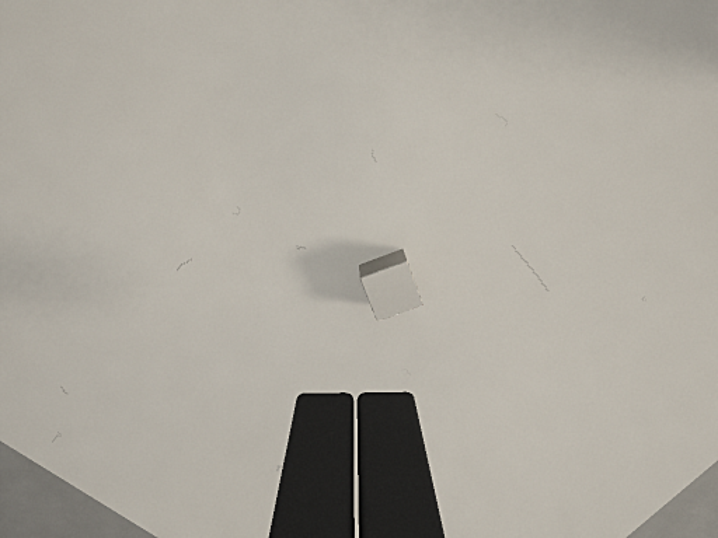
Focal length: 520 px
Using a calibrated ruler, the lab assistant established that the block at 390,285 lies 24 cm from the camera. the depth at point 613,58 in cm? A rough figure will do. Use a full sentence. The camera is separated from point 613,58 by 23 cm.
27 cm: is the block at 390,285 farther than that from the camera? no
